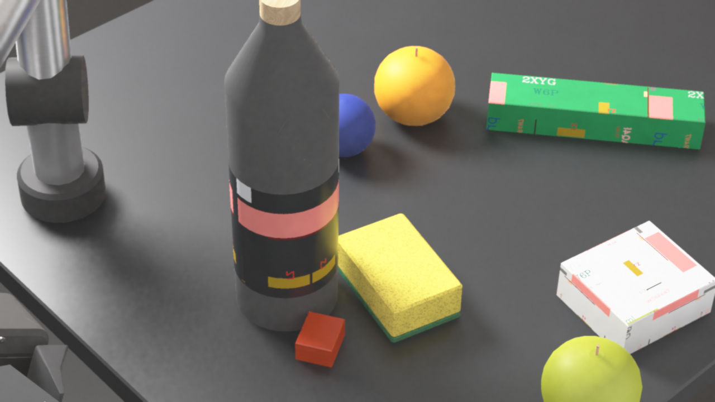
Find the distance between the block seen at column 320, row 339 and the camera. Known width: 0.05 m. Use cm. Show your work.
Real size = 5.0 cm (as stated)
Endpoints: (299, 334), (341, 344)
Apparent size = √((341 − 299)² + (344 − 334)²) = 43 px
Focal length ≈ 1580 px
Distance from the camera = focal length × real size / apparent size = 1580 × 5.0 / 43 = 183.7 cm
